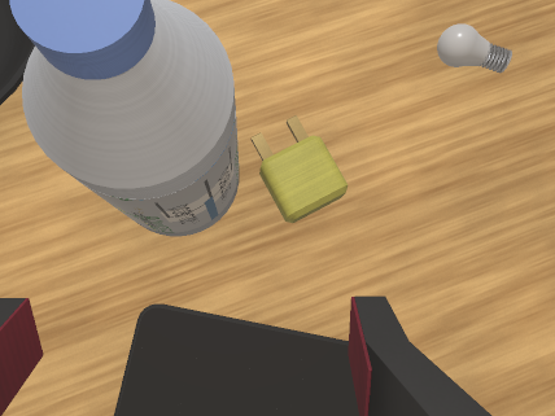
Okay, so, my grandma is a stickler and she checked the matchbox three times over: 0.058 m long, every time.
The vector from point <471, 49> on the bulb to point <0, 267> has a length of 0.282 m.
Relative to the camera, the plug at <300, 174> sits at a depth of 0.251 m.
